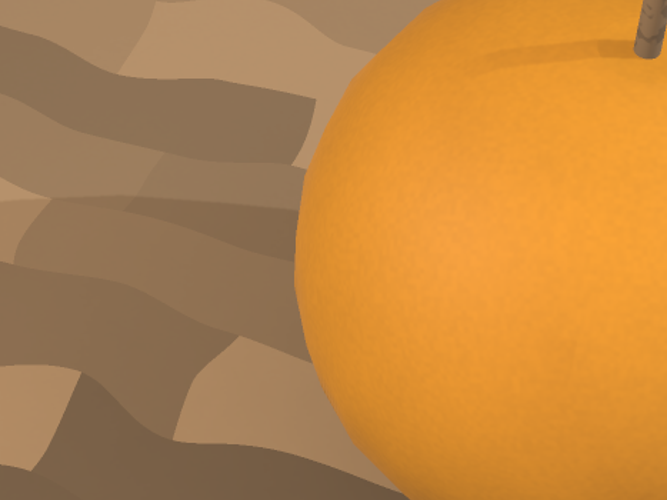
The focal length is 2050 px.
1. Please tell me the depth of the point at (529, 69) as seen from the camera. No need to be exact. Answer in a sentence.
Its depth is about 19 cm.
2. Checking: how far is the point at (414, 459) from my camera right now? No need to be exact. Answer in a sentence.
That's 20 cm.
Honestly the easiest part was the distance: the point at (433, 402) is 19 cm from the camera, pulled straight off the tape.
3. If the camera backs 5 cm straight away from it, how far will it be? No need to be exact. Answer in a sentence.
That comes to 24 cm.
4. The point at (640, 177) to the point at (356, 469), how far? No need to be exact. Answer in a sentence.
I get 6 cm.
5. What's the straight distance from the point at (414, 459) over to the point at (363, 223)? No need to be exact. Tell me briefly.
Straight line: 2 cm.
